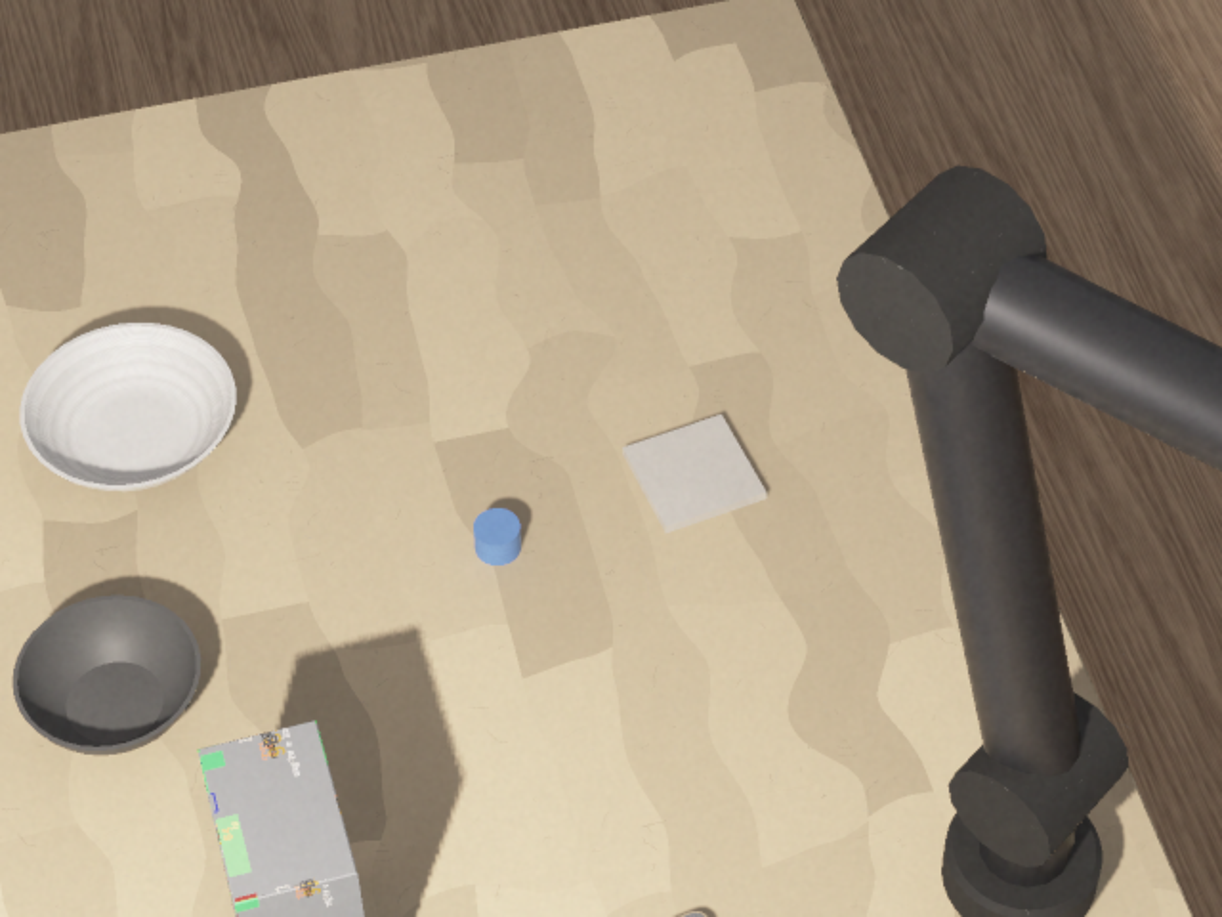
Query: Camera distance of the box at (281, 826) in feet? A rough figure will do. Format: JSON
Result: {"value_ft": 5}
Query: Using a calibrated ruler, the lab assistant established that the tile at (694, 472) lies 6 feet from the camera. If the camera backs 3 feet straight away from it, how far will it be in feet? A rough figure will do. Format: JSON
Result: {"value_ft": 9}
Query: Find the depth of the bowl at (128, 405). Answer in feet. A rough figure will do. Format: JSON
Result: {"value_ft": 6}
